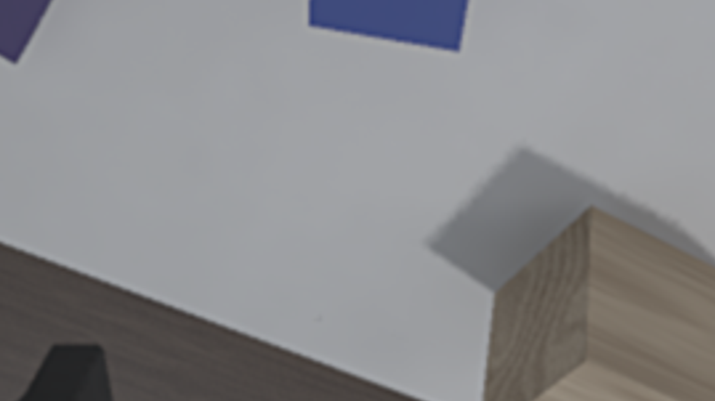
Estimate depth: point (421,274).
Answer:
31.4 cm
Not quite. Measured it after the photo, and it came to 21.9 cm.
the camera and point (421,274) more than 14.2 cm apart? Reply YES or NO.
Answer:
YES
